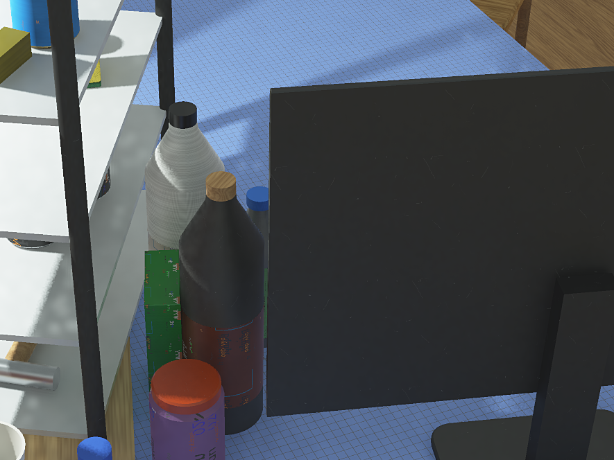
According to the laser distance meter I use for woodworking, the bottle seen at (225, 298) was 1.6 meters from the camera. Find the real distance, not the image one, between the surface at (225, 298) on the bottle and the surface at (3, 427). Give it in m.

It comes to 0.29 meters.

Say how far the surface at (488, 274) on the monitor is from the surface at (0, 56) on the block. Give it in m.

0.56 meters

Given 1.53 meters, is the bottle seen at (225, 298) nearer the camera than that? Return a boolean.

false

